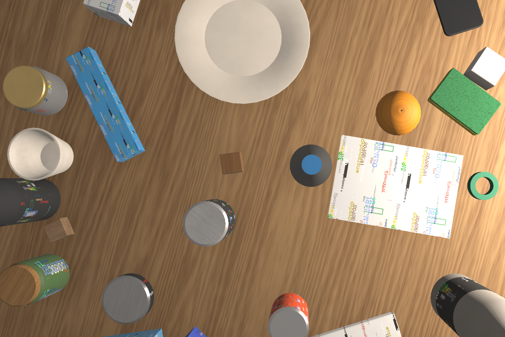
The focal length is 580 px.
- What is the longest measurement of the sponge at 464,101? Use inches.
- 4.3 inches.
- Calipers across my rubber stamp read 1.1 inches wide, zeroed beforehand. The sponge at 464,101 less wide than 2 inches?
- Nope.
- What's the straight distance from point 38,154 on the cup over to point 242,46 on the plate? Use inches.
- 16.3 inches.
